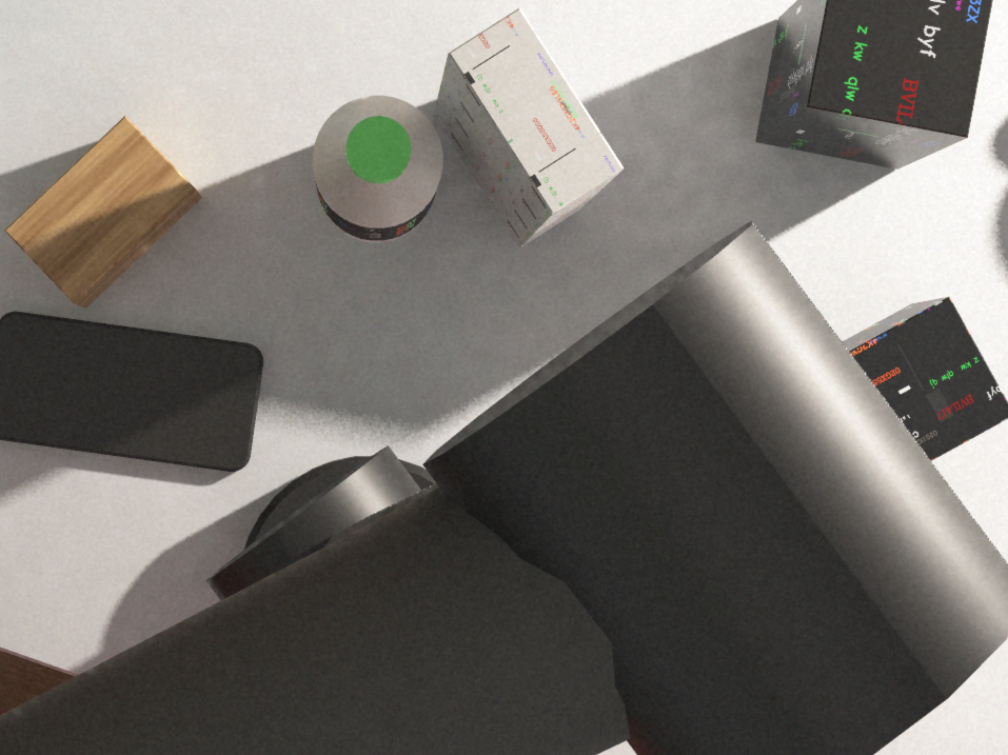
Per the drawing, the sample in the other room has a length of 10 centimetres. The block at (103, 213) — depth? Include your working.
Real size ≈ 8.5 cm
Edges: (43, 270), (164, 156)
Size in the image = √((164 − 43)² + (270 − 156)²) = 166 px
Focal length ≈ 2100 px
Depth = focal length × real size / size in the image = 2100 × 8.5 / 166 = 107.5 cm
